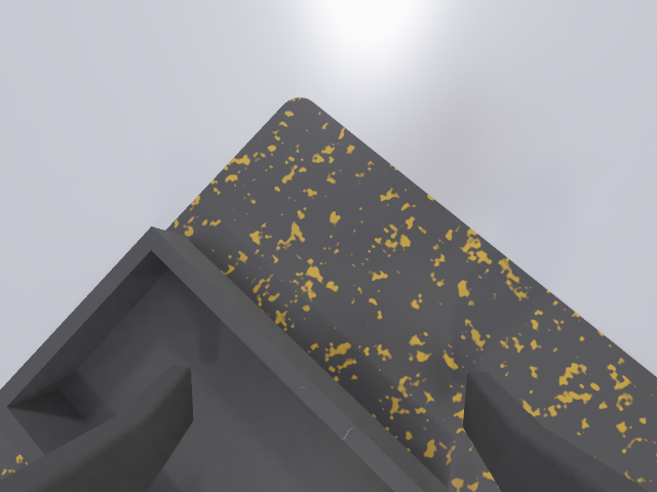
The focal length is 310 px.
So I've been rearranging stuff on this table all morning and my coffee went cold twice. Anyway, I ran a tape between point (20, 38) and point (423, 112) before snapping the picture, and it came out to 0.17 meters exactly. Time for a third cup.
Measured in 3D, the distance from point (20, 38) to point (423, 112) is 0.17 meters.
